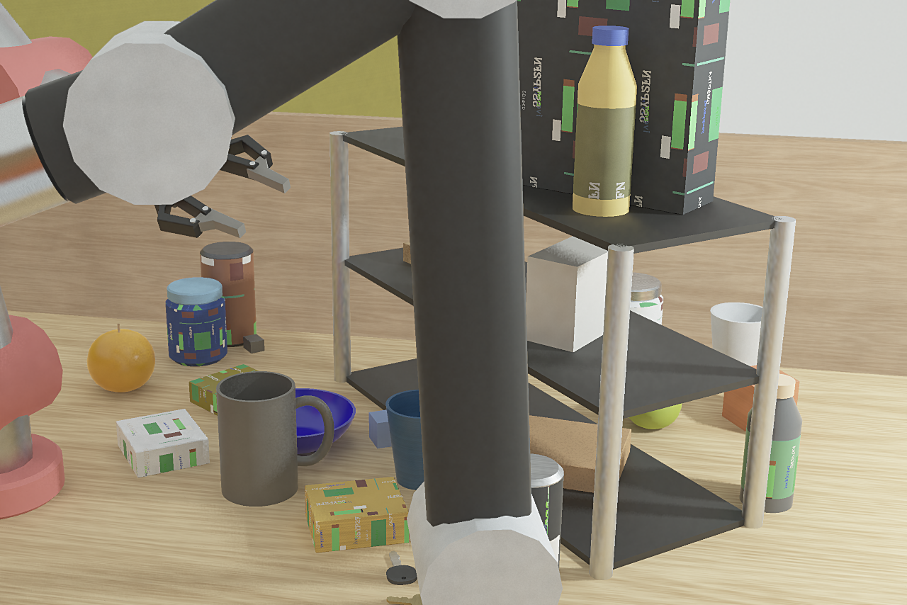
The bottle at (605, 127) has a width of 4.8 centimeters.
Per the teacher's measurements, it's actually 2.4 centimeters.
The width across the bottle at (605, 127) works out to 2.4 centimeters.
